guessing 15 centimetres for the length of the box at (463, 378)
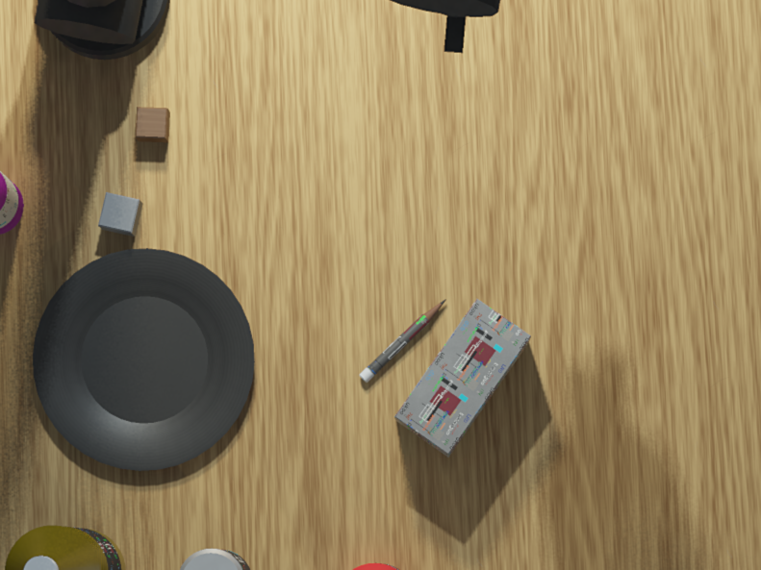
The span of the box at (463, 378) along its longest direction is 14 centimetres.
